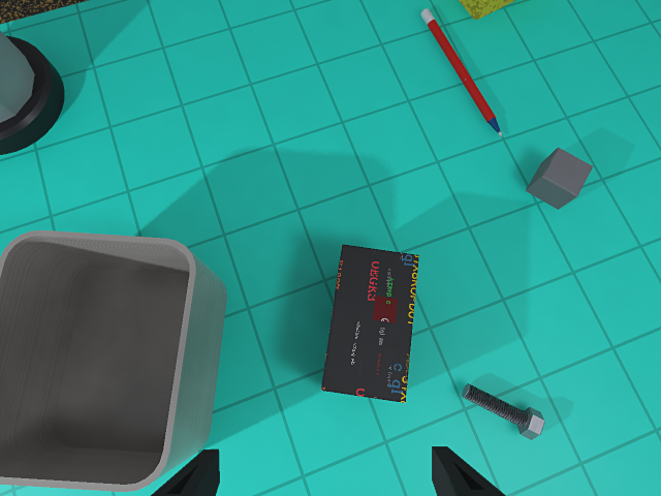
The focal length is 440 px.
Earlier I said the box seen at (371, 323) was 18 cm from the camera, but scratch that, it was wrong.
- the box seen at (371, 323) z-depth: 24 cm.
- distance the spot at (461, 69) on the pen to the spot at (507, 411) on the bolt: 25 cm.
